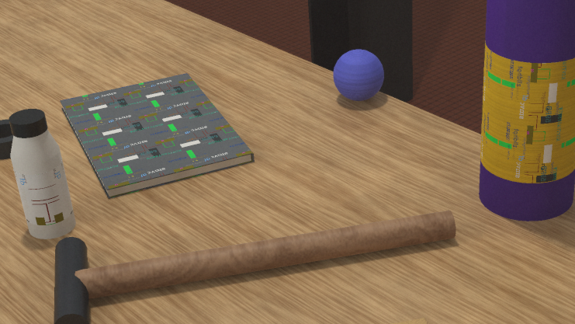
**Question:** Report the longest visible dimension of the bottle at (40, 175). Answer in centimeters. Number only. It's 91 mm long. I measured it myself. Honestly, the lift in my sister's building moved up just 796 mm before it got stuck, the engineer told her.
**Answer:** 9.1

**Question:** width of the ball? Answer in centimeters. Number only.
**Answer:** 4.3

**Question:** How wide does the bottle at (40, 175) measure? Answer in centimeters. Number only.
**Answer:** 3.2

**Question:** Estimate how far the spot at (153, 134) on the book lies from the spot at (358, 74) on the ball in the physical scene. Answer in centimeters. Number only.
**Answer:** 17.7

